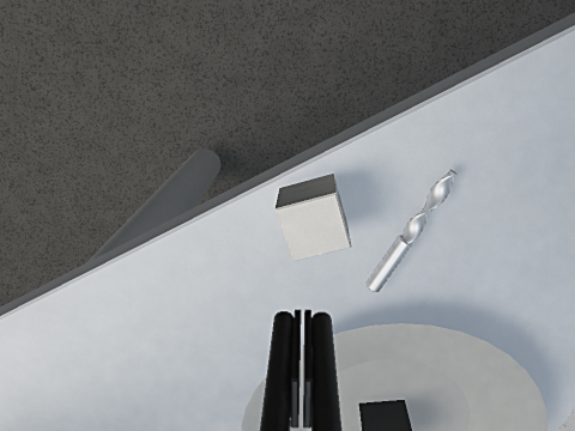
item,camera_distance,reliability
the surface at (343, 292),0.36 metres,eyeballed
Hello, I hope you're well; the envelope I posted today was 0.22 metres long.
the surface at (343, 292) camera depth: 0.283 metres
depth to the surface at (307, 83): 1.114 metres
